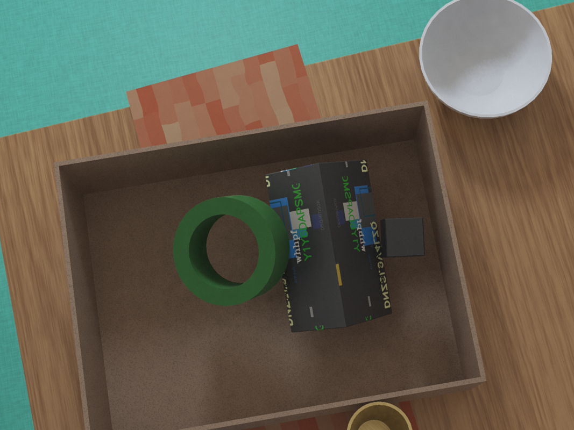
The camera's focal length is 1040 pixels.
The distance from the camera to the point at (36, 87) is 197 cm.
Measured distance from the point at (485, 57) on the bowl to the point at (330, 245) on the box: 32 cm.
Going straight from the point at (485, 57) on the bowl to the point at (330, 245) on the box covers 32 cm.
